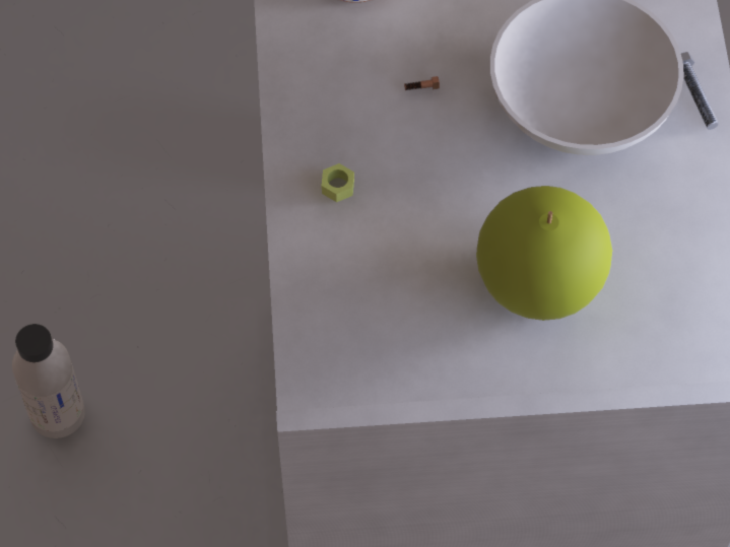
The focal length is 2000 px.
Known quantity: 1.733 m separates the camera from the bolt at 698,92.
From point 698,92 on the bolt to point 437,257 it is 0.276 m.
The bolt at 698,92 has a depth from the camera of 1.733 m.
